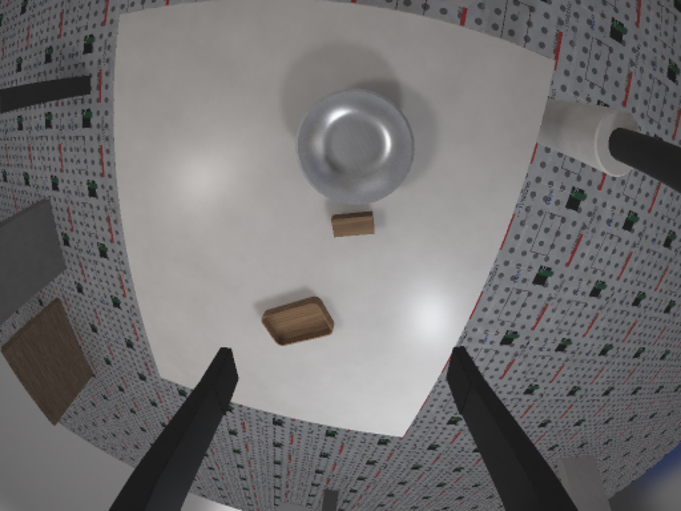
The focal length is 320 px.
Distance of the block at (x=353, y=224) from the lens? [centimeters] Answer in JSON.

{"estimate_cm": 39}

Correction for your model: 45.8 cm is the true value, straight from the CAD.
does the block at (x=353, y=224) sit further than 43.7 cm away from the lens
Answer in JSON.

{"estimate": true}

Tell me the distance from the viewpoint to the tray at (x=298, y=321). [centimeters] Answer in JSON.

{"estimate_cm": 57.9}

